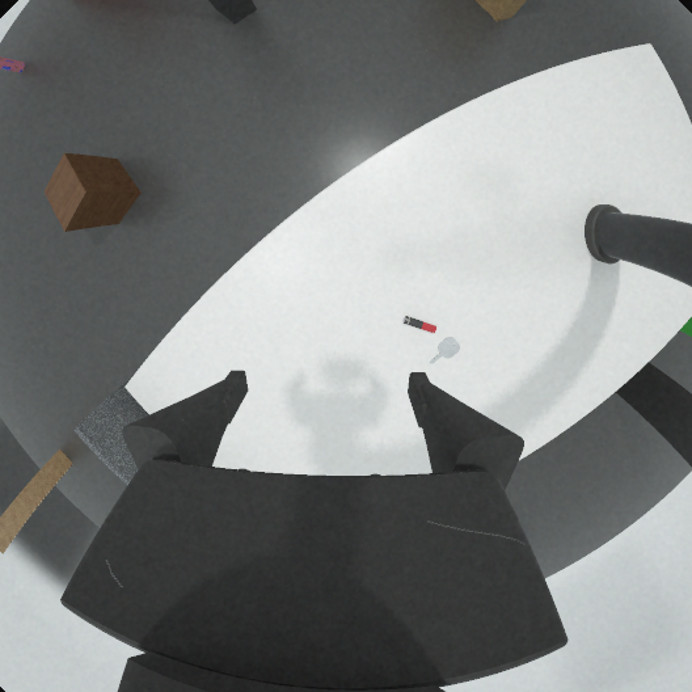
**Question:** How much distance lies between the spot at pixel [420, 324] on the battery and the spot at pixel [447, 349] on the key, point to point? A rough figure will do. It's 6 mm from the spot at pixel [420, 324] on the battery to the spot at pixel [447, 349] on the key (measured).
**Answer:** That 6 mm doesn't fit this picture. I'd estimate 6cm.

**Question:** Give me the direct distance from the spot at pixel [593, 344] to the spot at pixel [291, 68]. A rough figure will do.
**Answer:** About 140cm.

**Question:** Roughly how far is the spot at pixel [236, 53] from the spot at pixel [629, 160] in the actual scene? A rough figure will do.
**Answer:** About 148cm.

